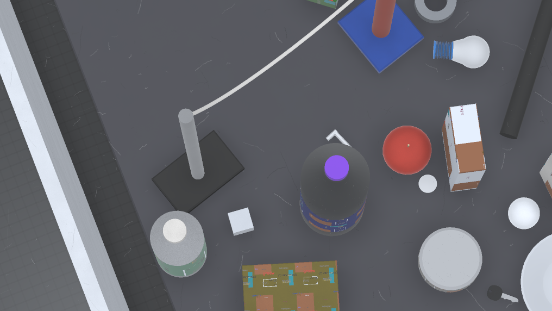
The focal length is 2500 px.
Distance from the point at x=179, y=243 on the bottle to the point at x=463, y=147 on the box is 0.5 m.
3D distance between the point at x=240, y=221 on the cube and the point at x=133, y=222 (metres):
1.13
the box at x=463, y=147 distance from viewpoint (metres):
4.15
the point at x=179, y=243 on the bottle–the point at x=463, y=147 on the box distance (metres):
0.5
